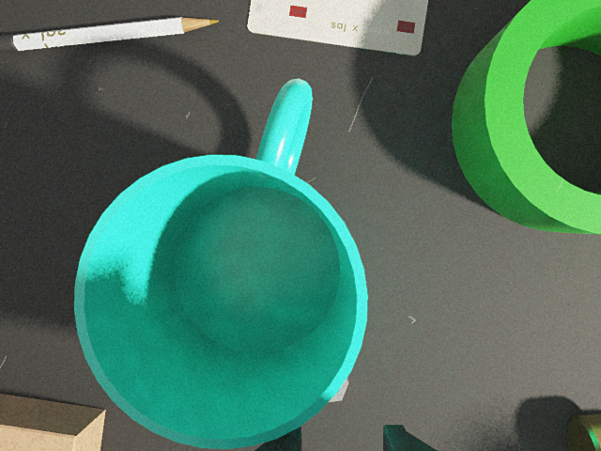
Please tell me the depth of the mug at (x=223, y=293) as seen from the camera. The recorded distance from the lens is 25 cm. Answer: 25 cm.
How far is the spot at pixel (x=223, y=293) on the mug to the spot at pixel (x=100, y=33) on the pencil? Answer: 14.1 cm.
